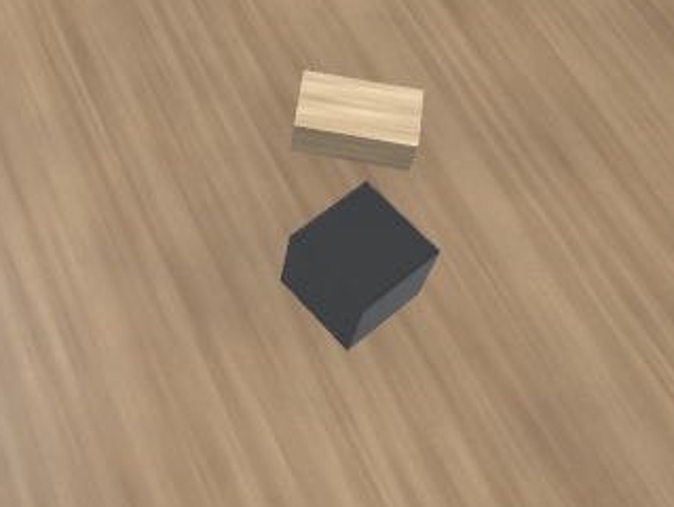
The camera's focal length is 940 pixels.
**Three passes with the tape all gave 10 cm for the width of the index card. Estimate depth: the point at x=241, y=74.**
approximately 28.5 cm

